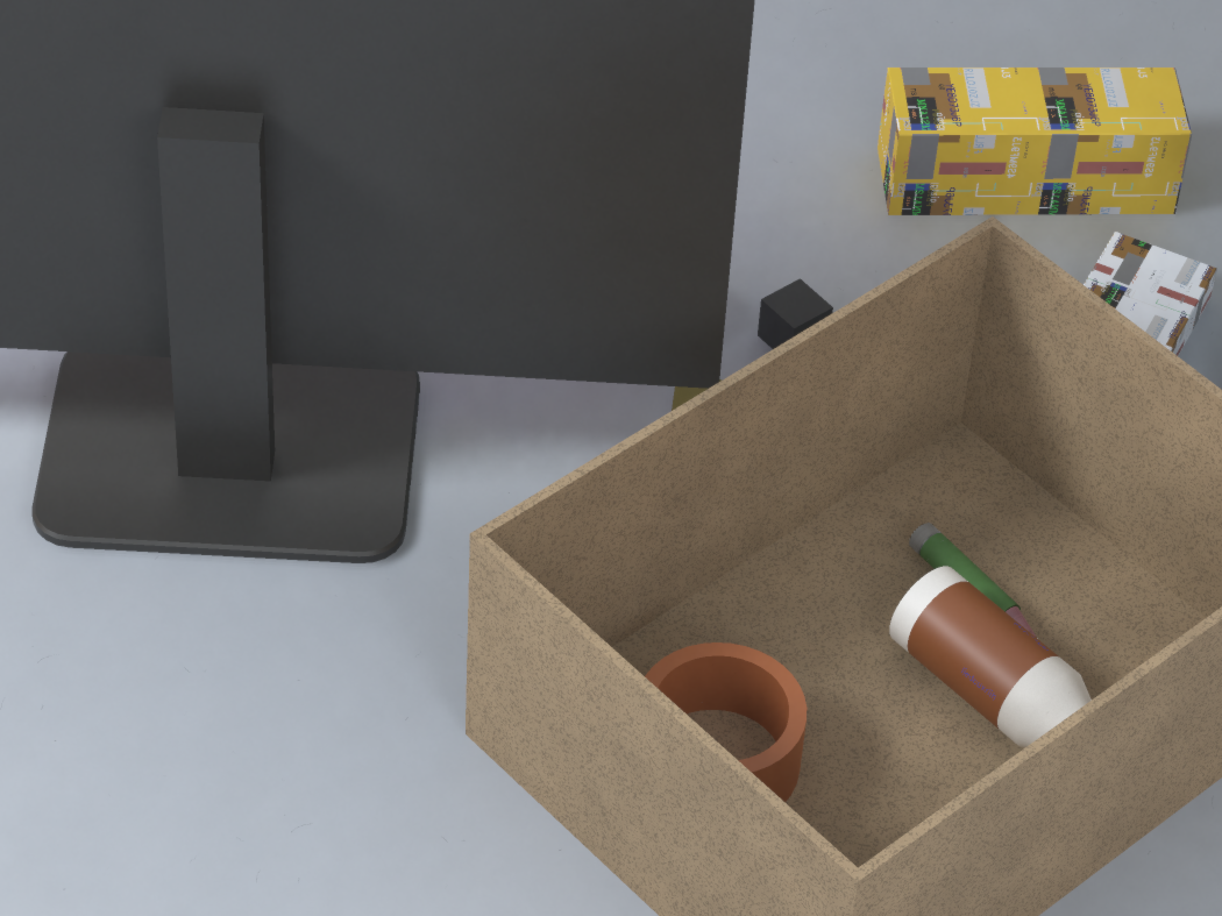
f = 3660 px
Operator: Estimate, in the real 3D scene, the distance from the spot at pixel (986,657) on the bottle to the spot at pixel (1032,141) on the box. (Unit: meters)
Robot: 0.43 meters
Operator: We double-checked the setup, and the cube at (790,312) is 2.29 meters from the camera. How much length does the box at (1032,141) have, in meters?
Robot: 0.2 meters
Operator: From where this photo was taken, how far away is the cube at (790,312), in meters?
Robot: 2.29 meters
